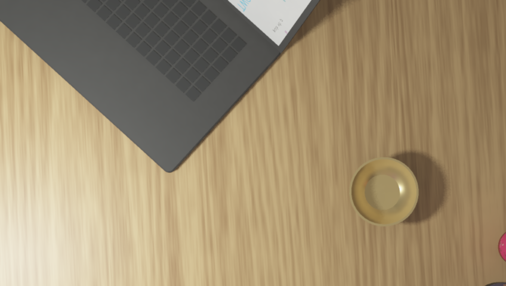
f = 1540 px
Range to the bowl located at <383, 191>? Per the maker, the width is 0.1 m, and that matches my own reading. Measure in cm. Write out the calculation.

Physical size = 10.0 cm (your figure)
Opposite edges: (349, 191), (417, 191)
Apparent size = 417 − 349 = 68 px
Distance = focal length × physical size / apparent size = 1540 × 10.0 / 68 = 226.5 cm
